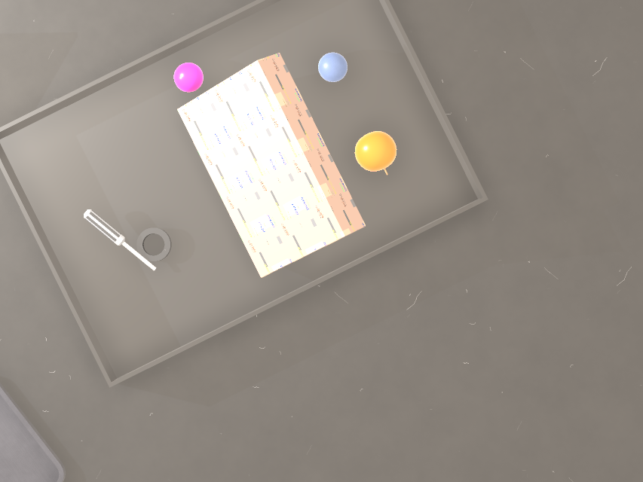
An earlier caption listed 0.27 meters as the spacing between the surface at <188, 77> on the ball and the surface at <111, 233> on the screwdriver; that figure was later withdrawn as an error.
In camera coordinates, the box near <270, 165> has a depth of 2.43 meters.
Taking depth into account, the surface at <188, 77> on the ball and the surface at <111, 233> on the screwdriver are 0.25 meters apart.
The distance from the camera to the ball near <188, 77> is 2.5 meters.
